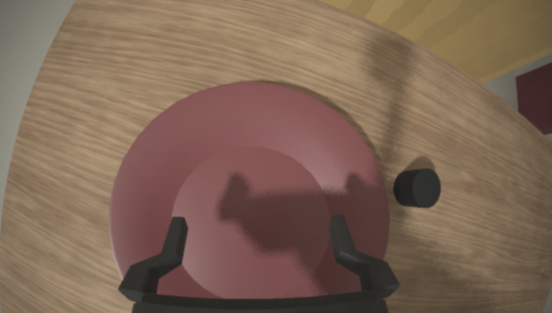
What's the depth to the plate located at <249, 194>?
20.4 centimeters
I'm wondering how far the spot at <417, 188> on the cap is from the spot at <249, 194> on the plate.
13.9 centimeters
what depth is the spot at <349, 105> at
23 centimeters
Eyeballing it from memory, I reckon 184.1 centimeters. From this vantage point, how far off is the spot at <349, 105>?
23 centimeters
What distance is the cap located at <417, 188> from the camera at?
19.9 centimeters
